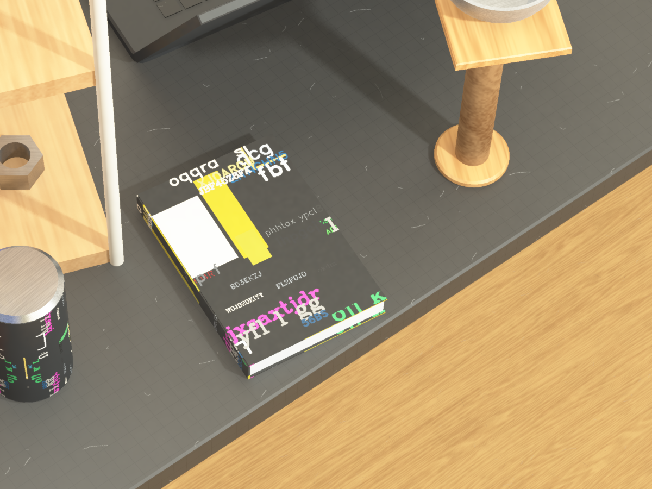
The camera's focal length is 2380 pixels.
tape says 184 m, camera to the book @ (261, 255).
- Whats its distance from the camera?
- About 184 cm, going by the photo. Is 184 m a typo?
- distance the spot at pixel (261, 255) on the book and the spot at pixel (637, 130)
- I get 34 cm.
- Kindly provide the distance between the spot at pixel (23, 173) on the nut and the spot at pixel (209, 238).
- Around 15 cm, point to point.
